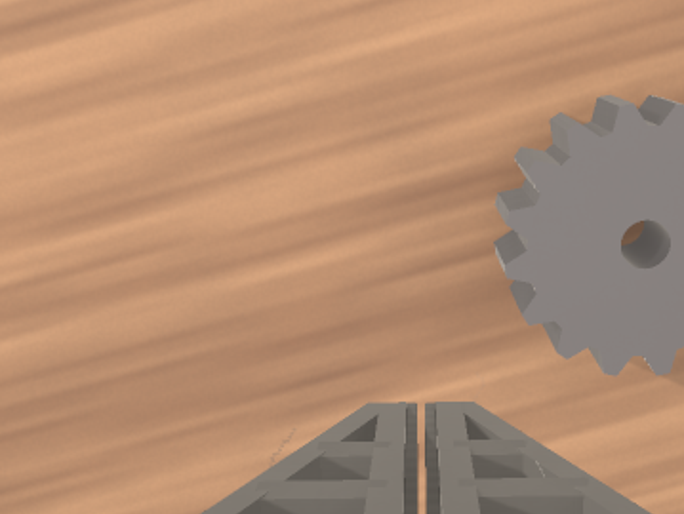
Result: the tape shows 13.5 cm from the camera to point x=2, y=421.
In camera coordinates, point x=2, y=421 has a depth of 13.5 cm.
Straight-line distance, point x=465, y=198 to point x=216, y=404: 4.8 cm.
